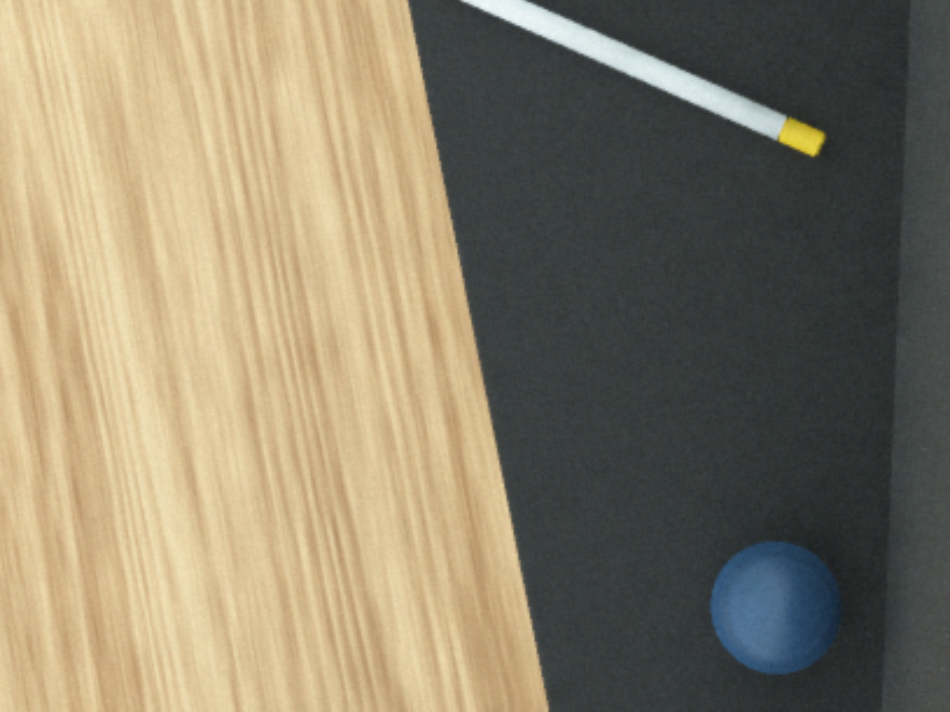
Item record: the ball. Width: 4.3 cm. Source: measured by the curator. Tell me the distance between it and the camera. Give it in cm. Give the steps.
True size ≈ 4.3 cm (from the question)
Endpoints: (730, 560), (822, 653)
Size in pixels = √((822 - 730)² + (653 - 560)²) = 131 px
Focal length ≈ 2400 px
Distance = focal length · true size / size in pixels = 2400 · 4.3 / 131 = 78.8 cm
